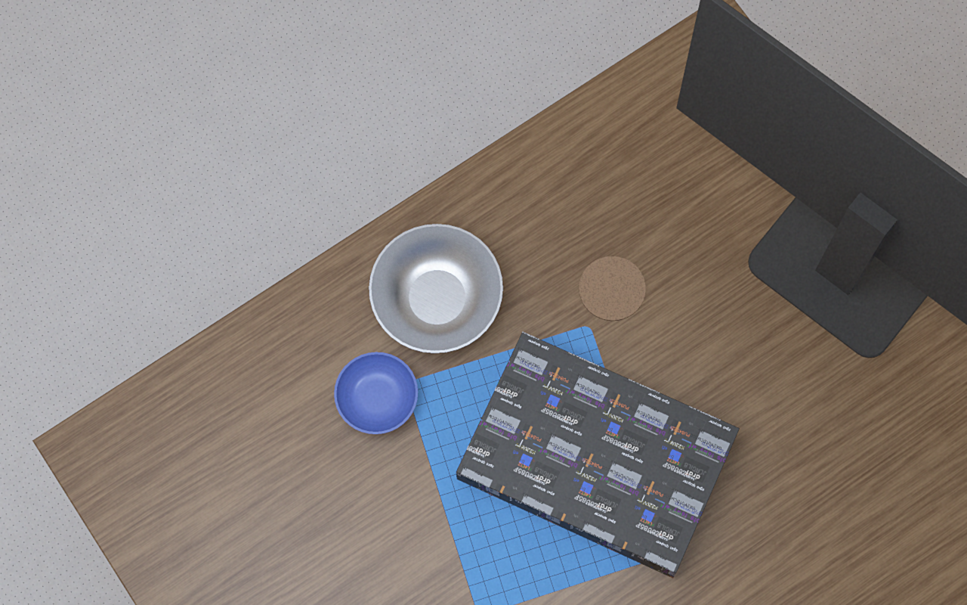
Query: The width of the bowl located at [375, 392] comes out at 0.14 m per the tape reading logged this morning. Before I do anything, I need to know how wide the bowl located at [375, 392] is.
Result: 0.14 m.
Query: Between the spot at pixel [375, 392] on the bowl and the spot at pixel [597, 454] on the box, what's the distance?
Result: About 0.39 m.
